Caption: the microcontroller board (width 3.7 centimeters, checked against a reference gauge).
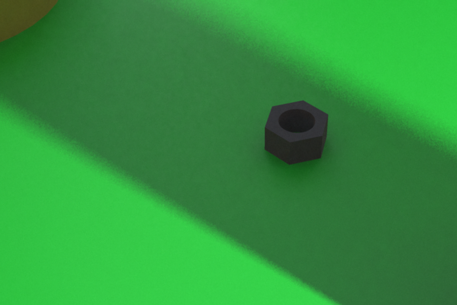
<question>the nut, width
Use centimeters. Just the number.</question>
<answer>2</answer>
